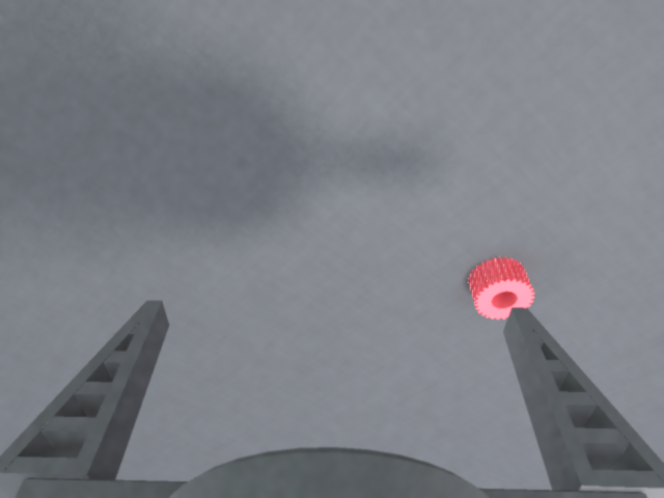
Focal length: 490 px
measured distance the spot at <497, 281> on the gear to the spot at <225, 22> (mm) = 154
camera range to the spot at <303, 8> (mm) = 160
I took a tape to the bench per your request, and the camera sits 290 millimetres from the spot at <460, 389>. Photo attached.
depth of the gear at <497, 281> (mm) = 212
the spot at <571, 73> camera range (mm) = 166
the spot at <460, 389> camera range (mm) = 290
